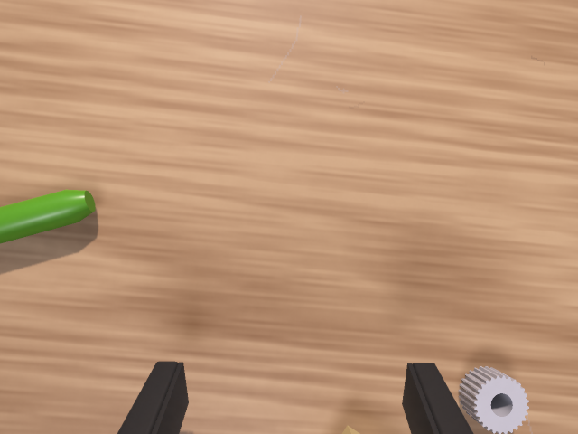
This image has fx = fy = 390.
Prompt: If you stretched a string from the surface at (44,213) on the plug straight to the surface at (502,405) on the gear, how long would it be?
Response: Roughly 190 mm

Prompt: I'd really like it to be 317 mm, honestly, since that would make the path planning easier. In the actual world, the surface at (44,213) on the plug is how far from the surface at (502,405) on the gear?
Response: Roughly 190 mm

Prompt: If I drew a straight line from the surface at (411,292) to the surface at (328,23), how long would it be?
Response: Roughly 120 mm

